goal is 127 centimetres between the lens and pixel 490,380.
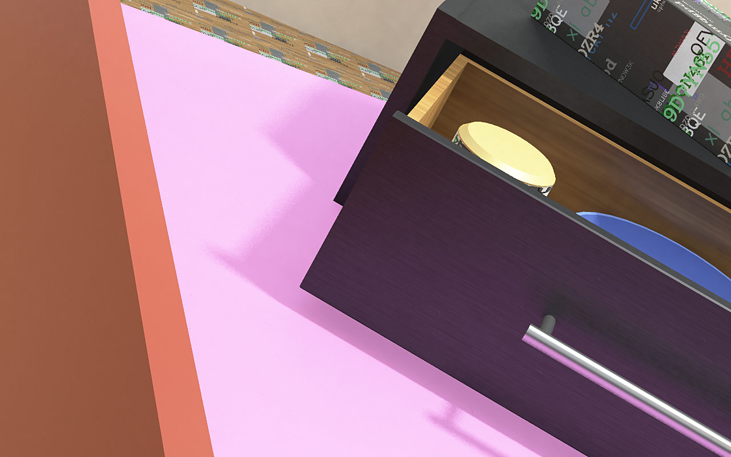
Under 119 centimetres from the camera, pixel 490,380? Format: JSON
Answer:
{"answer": true}
